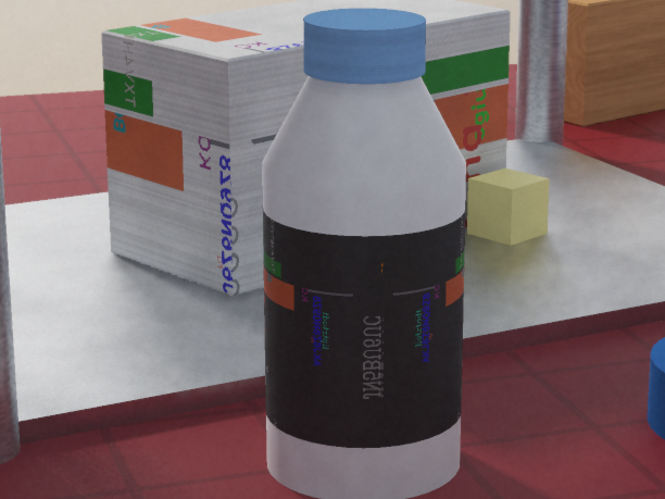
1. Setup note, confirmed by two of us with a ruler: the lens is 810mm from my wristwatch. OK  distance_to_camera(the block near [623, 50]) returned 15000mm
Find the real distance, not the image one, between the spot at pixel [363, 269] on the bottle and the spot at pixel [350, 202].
17mm
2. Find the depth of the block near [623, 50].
That 15000mm doesn't fit this picture. I'd estimate 845mm.
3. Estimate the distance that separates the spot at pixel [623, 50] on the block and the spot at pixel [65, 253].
322mm
